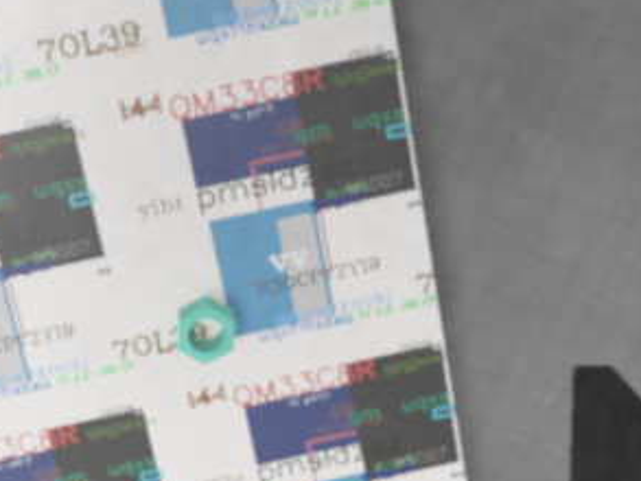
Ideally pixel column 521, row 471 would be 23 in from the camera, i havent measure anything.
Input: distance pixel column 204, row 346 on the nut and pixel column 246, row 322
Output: 0.4 in
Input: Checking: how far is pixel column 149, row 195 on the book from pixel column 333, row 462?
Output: 3.3 in
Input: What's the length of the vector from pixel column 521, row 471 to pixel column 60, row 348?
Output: 5.1 in
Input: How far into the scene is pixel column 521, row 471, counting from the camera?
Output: 11.8 in
